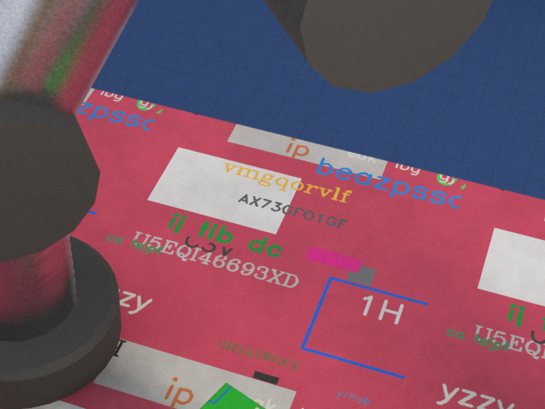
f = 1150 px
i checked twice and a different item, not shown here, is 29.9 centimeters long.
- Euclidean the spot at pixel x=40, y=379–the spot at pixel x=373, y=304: 21.8 centimeters
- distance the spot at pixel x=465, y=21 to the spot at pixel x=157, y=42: 149 centimeters
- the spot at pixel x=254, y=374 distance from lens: 69.3 centimeters
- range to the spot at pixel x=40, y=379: 64.9 centimeters
